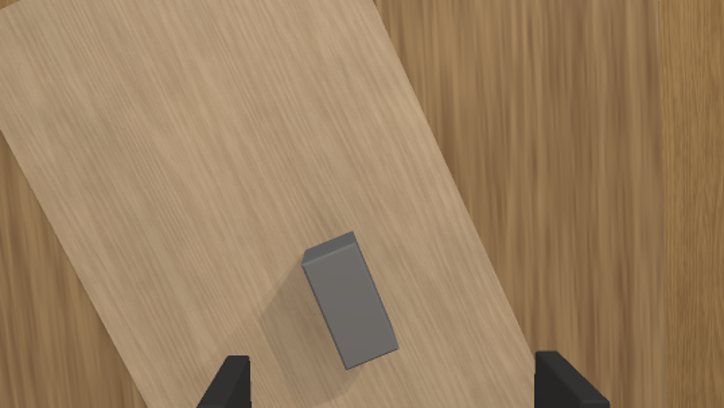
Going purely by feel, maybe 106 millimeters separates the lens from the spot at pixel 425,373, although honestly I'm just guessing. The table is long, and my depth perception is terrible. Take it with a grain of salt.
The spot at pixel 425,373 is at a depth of 299 millimeters.
